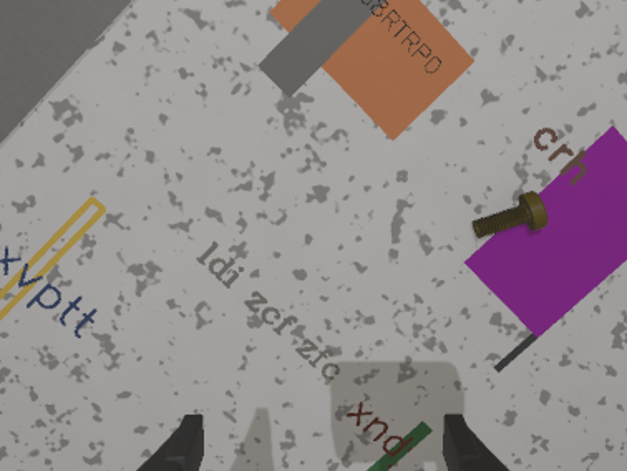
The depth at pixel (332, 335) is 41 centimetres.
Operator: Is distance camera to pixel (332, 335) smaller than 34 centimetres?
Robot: No
